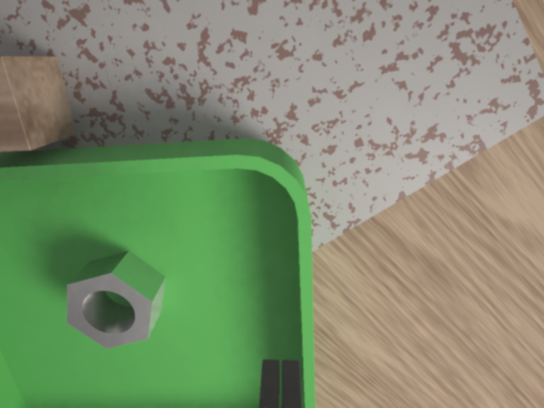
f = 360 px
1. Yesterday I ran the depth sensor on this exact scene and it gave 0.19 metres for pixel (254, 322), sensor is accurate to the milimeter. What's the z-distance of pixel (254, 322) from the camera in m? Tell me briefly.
0.19 metres.
